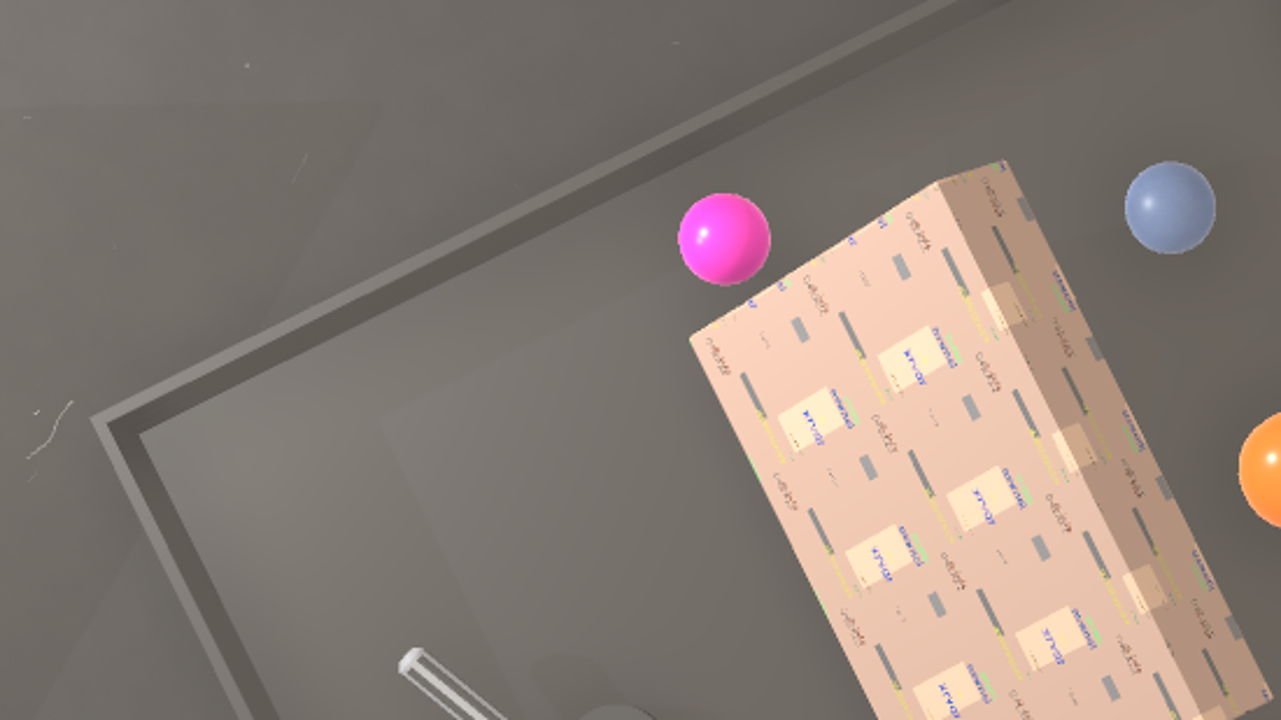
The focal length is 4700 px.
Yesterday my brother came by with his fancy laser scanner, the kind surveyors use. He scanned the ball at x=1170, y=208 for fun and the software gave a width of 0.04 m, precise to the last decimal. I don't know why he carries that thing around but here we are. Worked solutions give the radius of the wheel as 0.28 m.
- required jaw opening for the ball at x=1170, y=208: 0.04 m.
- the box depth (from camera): 2.05 m.
